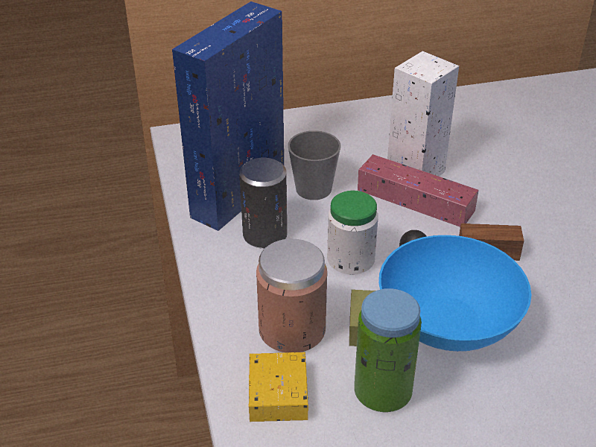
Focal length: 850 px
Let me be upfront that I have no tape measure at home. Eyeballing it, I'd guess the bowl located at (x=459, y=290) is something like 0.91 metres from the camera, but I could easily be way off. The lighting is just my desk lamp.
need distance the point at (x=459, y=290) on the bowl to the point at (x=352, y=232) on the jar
0.169 metres.

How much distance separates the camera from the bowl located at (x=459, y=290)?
1.172 metres.

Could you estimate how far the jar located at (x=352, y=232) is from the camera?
1.15 metres.

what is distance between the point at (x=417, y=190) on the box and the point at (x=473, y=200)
0.084 metres.

